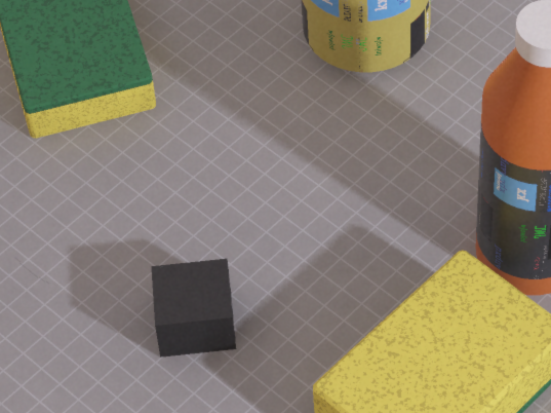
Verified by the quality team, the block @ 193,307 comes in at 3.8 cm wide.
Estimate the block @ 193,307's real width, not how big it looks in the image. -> 3.8 cm.
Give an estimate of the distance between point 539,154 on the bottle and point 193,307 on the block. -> 19.2 cm.
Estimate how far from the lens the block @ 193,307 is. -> 107.5 cm.
